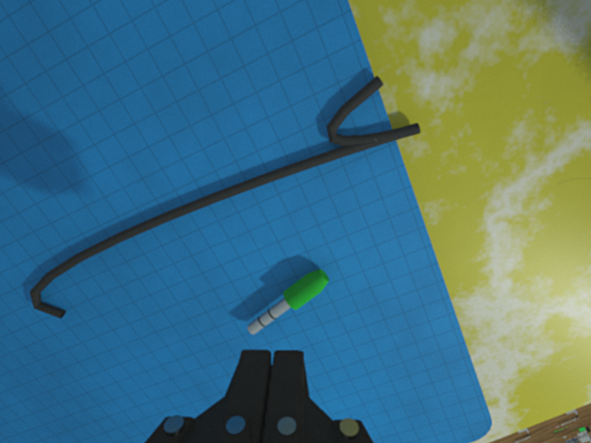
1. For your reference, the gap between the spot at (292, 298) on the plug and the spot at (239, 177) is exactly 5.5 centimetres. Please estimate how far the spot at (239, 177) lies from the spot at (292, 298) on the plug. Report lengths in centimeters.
From what you told me, 5.5 centimetres.
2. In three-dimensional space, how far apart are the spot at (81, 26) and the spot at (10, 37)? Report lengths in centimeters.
Straight line: 2.6 centimetres.
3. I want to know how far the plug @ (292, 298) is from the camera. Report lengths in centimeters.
13.8 centimetres.
